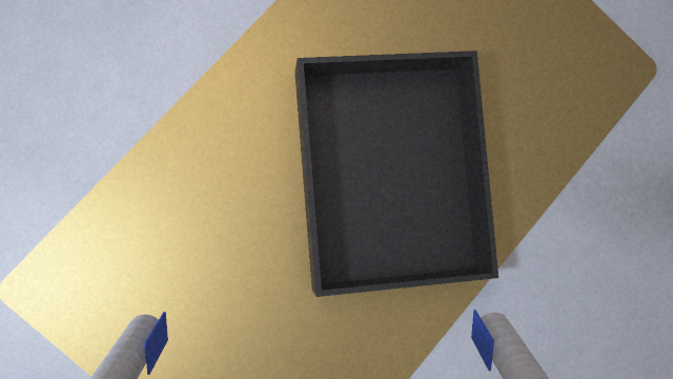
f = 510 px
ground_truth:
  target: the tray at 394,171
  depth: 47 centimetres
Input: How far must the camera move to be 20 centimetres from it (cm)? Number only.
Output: 27
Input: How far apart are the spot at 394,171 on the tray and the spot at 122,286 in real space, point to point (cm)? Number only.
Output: 26
